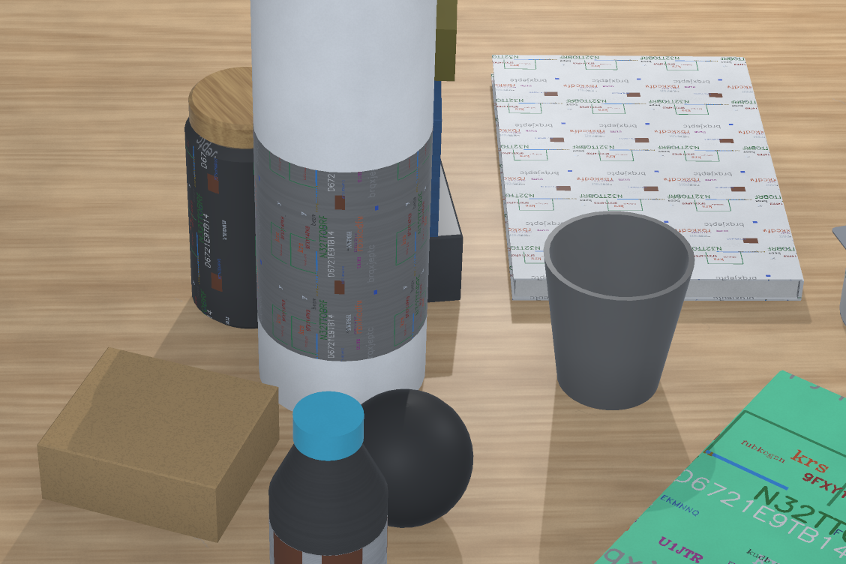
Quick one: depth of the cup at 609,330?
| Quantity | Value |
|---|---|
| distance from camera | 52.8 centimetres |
Depth: 52.8 centimetres.
